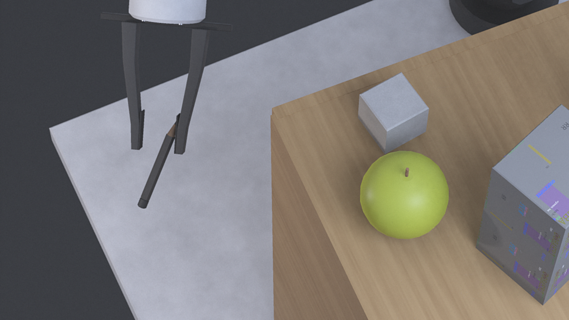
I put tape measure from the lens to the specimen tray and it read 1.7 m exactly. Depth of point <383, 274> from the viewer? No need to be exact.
1.4 m.

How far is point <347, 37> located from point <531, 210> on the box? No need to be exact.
0.7 m.

